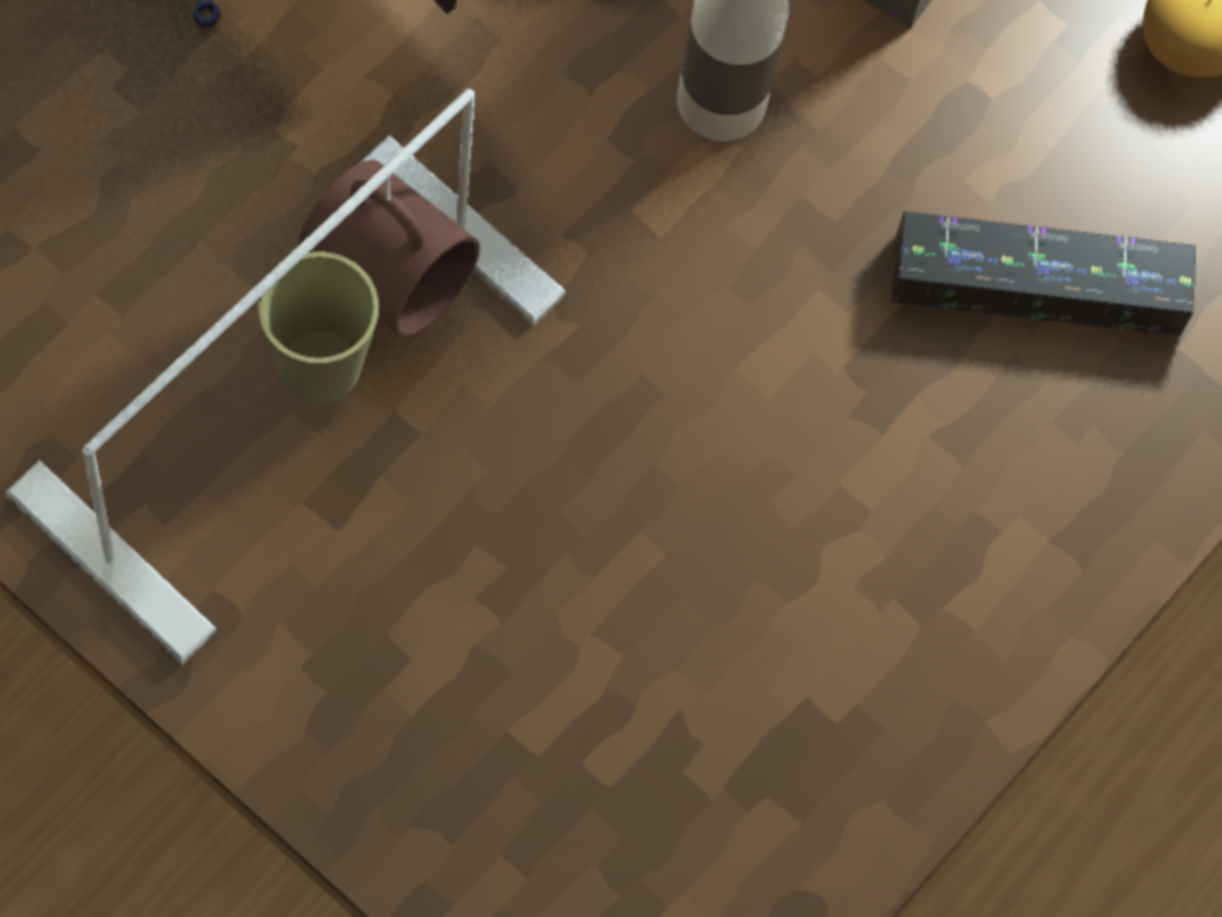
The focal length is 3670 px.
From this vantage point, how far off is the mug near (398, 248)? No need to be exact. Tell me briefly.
2.3 metres from the camera.
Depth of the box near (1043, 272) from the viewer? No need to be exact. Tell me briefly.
That's 2.4 metres.
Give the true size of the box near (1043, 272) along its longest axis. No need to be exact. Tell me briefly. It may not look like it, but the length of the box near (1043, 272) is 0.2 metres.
According to the information above, 0.2 metres.
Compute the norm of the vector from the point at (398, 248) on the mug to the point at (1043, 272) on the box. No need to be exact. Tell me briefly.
I get 0.4 metres.
